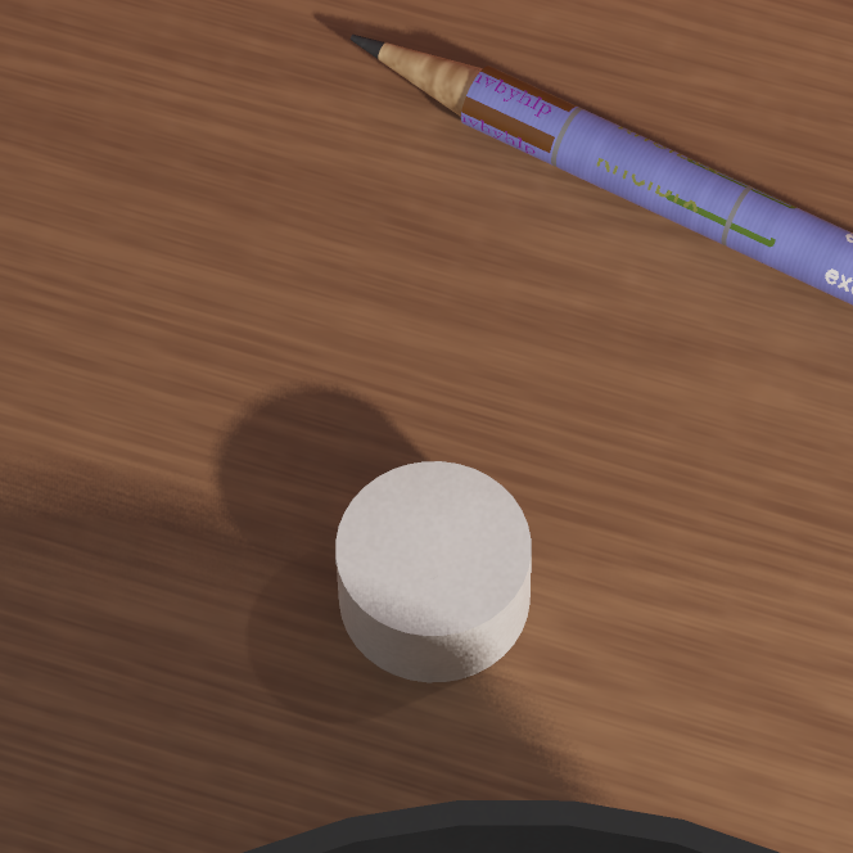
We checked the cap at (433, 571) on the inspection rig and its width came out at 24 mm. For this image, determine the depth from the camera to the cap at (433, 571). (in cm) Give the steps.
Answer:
Physical size ≈ 2.4 cm (given)
Opposite edges: (337, 571), (529, 571)
Size in the image = 529 − 337 = 192 px
Focal length ≈ 3690 px
Distance = focal length × physical size / size in the image = 3690 × 2.4 / 192 = 46.1 cm
